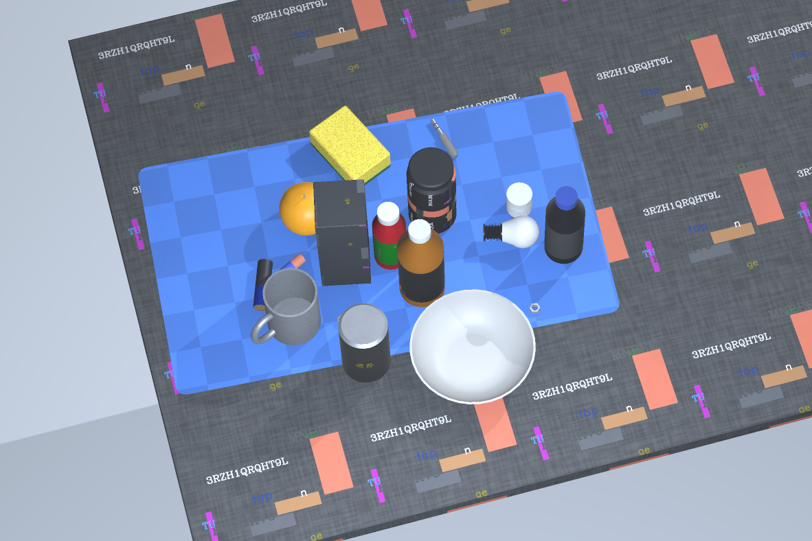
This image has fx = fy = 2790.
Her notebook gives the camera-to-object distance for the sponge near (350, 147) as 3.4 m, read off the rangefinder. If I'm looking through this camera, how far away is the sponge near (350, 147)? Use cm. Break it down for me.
Distance ≈ 340.0 cm (given)
There's nothing to calculate: the depth is 340.0 cm.
